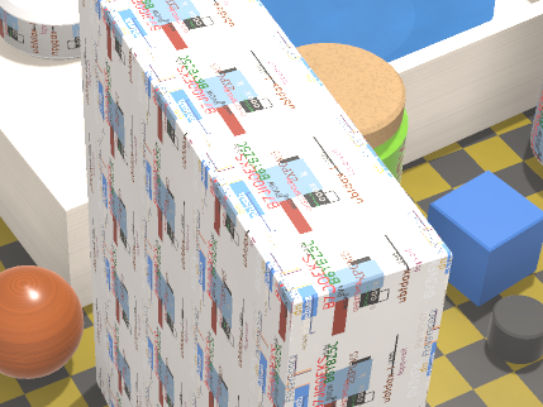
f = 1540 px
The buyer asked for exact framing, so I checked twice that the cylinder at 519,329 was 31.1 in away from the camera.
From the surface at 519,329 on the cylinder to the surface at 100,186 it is 9.7 in.
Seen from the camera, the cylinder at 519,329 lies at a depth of 31.1 in.
